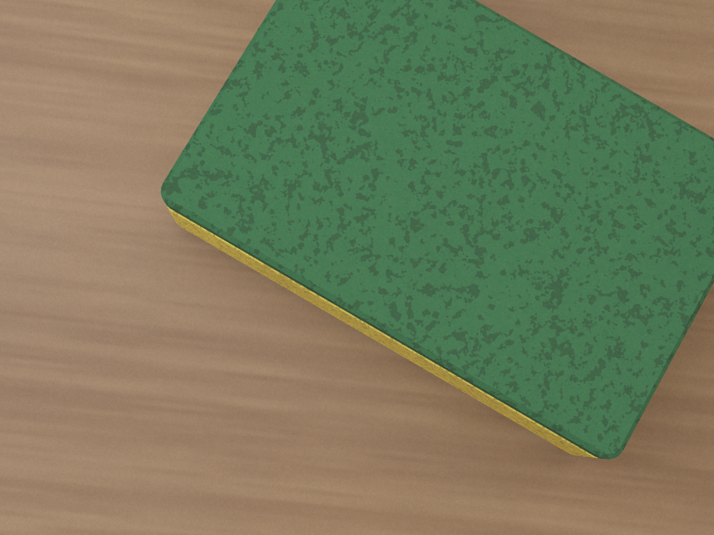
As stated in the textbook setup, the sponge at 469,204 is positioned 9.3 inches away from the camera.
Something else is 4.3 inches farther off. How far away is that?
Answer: That would be 13.6 inches.
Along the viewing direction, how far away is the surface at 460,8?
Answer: 9.5 inches from the camera.
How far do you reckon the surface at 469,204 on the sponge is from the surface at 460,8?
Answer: 1.5 inches
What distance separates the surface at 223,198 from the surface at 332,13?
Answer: 1.6 inches
